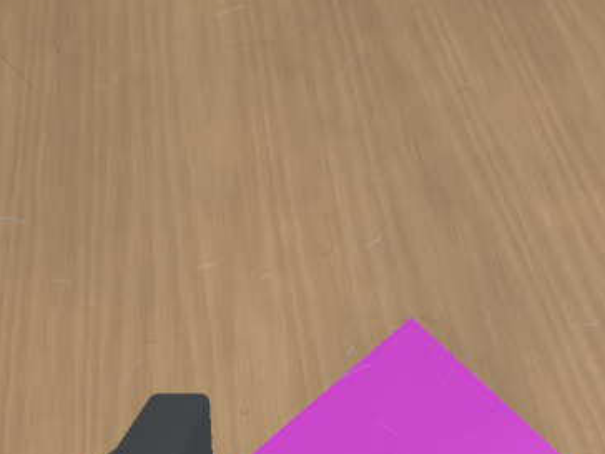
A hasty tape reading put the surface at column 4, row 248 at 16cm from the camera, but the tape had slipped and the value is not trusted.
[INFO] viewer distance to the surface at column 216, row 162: 21cm
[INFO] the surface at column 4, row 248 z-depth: 19.9cm
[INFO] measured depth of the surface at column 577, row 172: 19.8cm
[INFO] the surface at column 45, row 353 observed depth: 18cm
